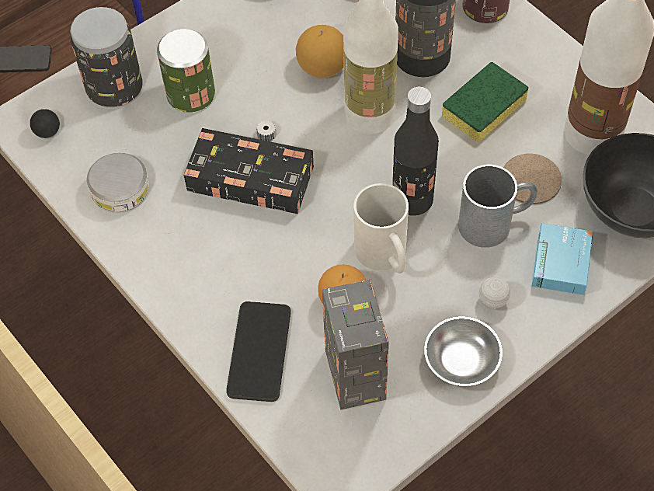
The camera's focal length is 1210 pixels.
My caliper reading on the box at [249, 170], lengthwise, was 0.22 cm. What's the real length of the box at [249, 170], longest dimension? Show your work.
0.22 cm can't be right, so I'll go by the picture.
Distance ≈ 172.1 cm
Endpoints: (190, 158), (308, 182)
Size in pixels = √((308 − 190)² + (182 − 158)²) = 120 px
True size = distance × size in pixels / focal length = 172.1 × 120 / 1210 = 17.1 cm
